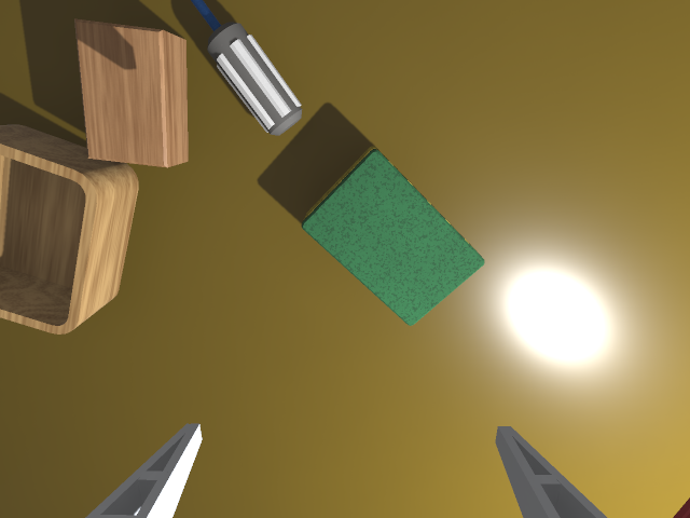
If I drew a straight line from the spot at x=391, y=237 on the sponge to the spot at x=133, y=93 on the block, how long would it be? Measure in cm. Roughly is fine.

15 centimeters or so.

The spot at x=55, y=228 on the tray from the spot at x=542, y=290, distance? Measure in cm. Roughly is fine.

~31 centimeters

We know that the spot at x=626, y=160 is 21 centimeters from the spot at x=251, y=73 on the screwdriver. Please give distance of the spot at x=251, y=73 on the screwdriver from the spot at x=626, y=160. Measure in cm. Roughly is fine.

Straight line: 21 centimeters.

